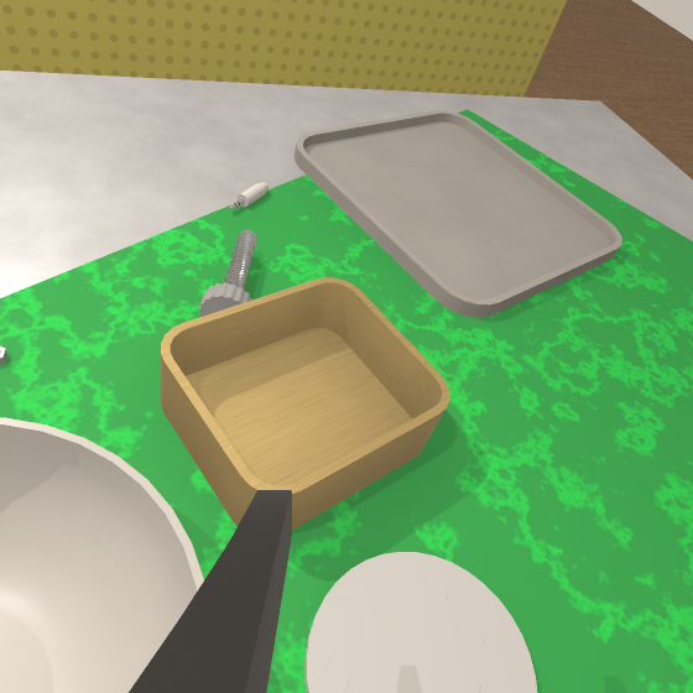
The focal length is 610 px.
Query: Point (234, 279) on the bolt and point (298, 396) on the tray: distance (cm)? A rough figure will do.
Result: 8 centimetres.
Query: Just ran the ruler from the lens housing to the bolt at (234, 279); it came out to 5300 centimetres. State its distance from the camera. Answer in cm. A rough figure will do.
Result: I think there's been a mix-up: it looks like 35 centimetres, not 5300 centimetres.
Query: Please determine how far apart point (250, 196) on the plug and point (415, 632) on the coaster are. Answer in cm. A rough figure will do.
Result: 30 centimetres.
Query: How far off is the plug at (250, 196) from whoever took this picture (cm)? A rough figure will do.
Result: 43 centimetres.
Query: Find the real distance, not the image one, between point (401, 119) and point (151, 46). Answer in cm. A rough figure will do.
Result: 29 centimetres.
